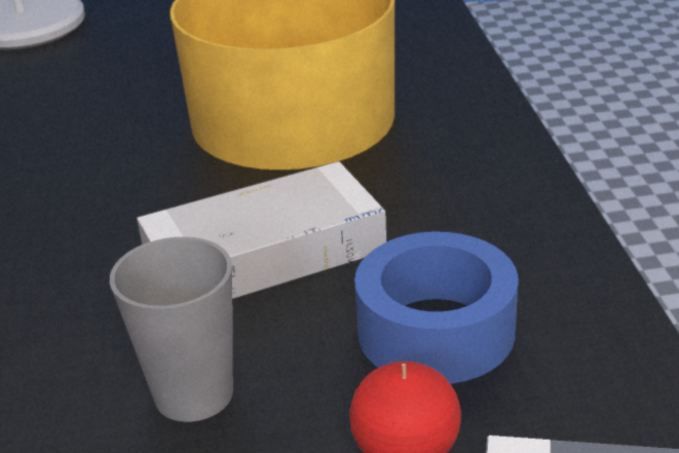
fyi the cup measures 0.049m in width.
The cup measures 0.049m across.
